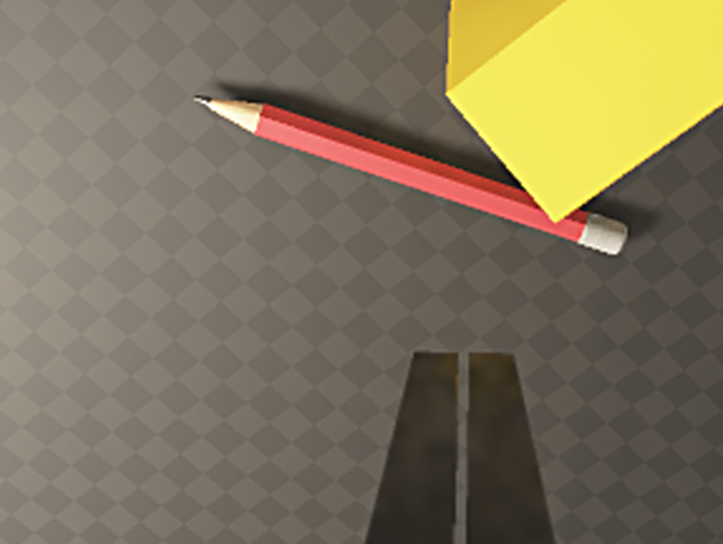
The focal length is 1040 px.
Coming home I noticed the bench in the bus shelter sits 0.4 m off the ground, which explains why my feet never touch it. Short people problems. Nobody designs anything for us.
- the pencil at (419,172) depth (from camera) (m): 0.323
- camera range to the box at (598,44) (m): 0.215
